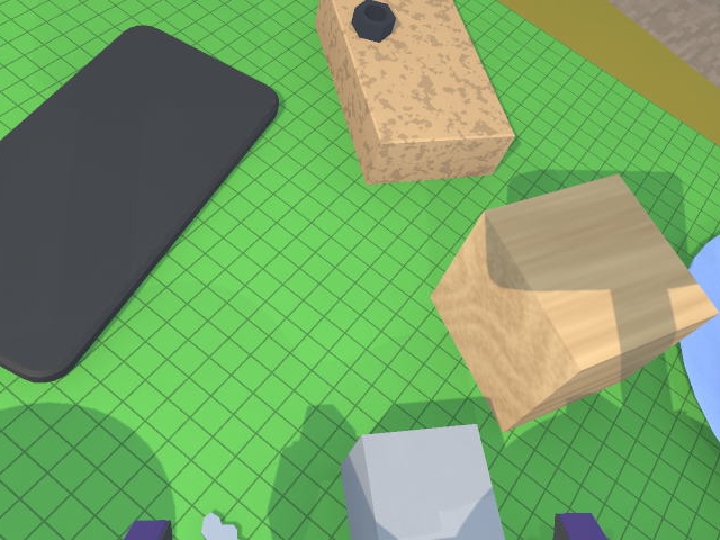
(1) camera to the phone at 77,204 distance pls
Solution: 9.9 inches.
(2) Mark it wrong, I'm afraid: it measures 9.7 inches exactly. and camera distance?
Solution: 9.7 inches.
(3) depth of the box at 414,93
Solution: 11.2 inches.
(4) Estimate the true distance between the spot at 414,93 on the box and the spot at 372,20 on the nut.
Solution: 1.4 inches.
